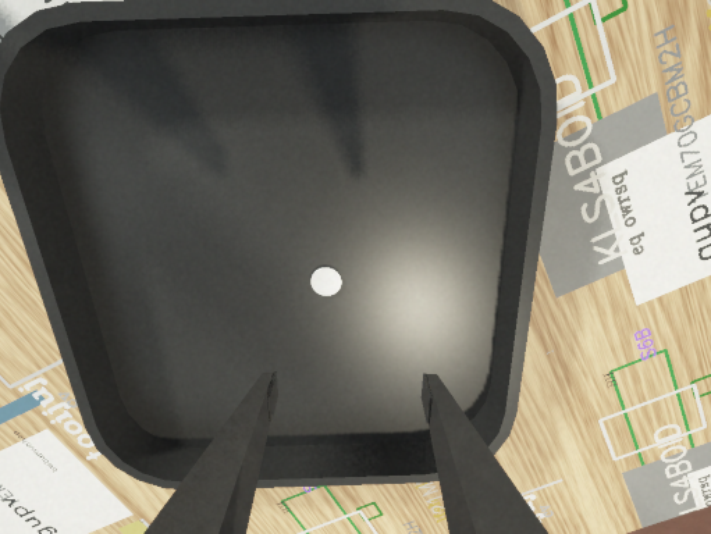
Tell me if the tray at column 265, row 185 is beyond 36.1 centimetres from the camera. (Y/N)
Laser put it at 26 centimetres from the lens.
N.
